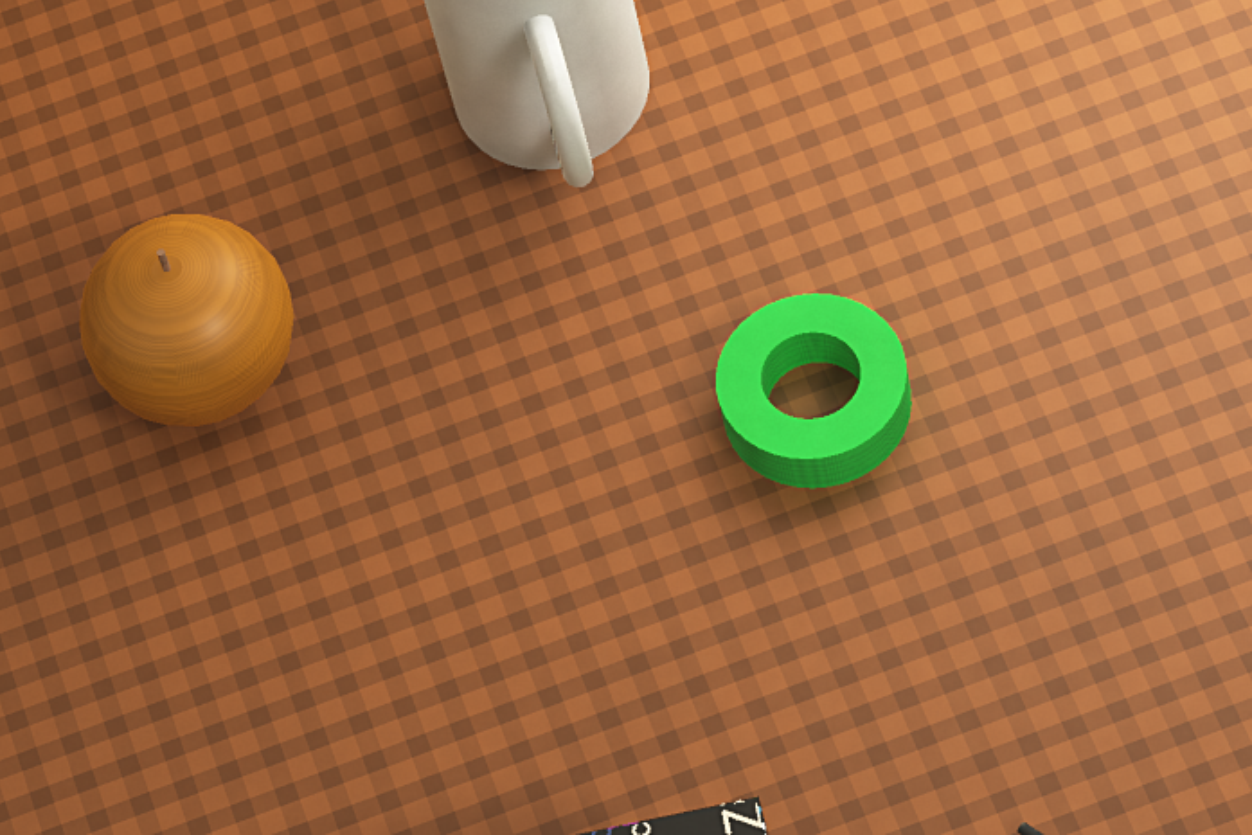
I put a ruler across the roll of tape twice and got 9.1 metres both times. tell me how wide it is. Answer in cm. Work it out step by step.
9.1 metres can't be right, so I'll go by the picture.
Distance from the camera ≈ 173.7 cm
Endpoints: (722, 409), (907, 372)
Size in the image = √((907 − 722)² + (409 − 372)²) = 189 px
Focal length ≈ 5480 px
True size = distance from the camera × size in the image / focal length = 173.7 × 189 / 5480 = 6.0 cm
